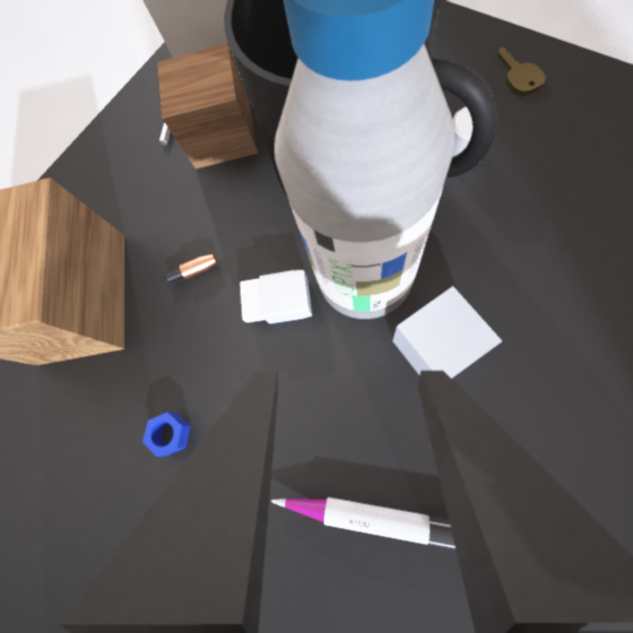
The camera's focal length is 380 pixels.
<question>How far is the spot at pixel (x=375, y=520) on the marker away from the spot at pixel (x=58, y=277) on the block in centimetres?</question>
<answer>about 18.6 centimeters</answer>
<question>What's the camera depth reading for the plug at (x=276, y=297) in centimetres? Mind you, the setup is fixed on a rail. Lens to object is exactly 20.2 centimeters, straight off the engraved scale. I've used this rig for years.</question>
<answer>20.2 centimeters</answer>
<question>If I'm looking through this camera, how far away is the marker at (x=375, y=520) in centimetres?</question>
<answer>about 17 centimeters</answer>
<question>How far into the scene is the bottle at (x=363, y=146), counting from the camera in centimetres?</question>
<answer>about 9.2 centimeters</answer>
